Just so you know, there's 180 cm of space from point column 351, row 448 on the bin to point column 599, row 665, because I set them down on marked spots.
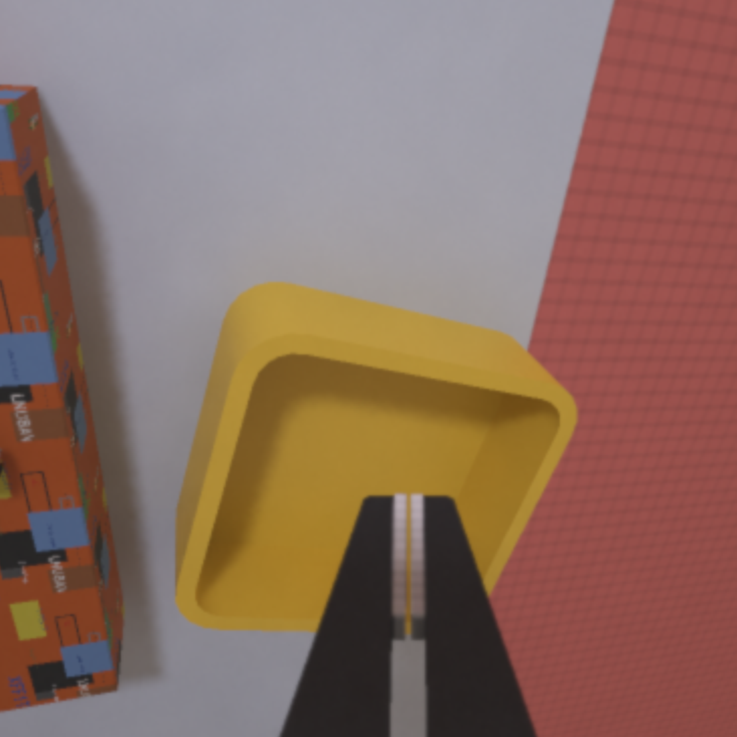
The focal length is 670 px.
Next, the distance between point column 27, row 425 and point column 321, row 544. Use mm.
about 147mm

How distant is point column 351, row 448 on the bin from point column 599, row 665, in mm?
1800mm

